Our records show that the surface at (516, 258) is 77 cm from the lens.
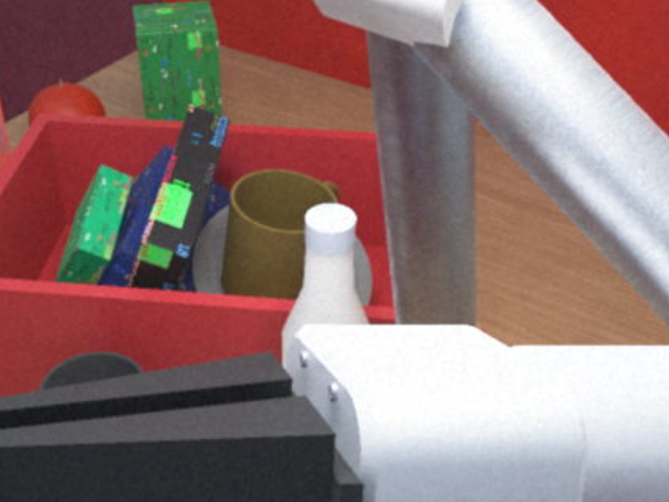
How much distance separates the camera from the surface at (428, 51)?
28.9 cm from the camera.
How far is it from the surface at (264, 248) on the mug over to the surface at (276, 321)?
It comes to 5.5 cm.
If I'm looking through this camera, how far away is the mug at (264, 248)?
59.7 cm from the camera.
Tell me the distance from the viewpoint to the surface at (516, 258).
The depth is 77 cm.
